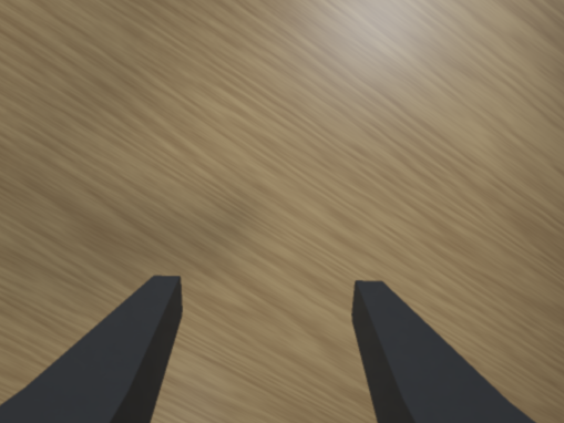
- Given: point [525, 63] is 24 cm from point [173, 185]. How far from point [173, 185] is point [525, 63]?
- It's 24 cm, as stated.
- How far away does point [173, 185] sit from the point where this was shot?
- That's 30.9 cm.
